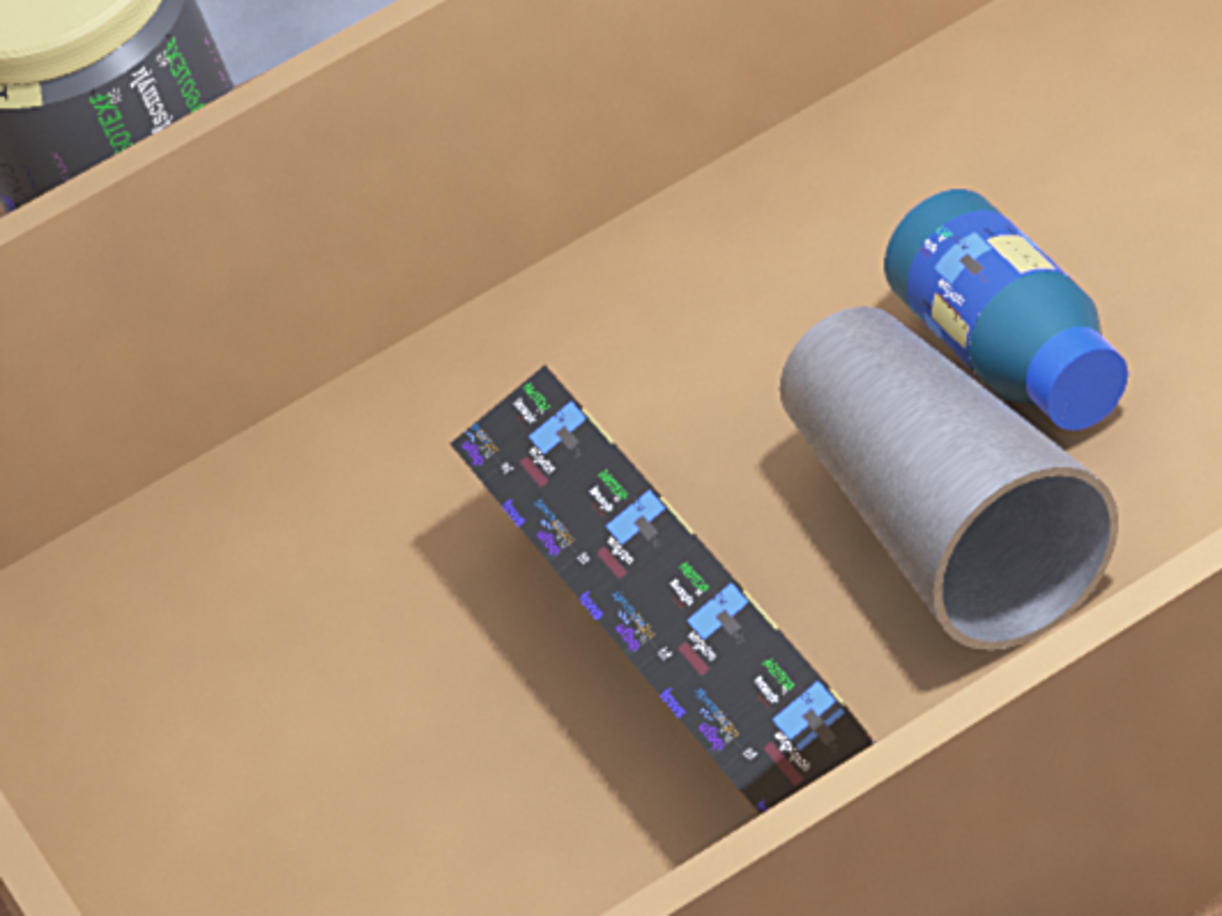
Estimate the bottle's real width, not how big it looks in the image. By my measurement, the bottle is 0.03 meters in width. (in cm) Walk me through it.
Actual size ≈ 3.0 cm (as stated)
Answer: 3.0 cm
